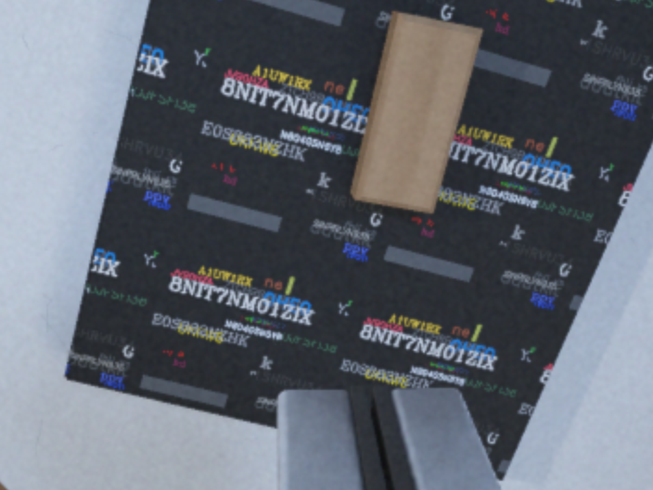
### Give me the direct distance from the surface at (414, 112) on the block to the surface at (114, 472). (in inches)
5.4 inches

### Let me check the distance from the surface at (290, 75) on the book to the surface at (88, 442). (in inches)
4.8 inches

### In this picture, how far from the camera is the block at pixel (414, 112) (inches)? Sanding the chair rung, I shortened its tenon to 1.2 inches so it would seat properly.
7.7 inches

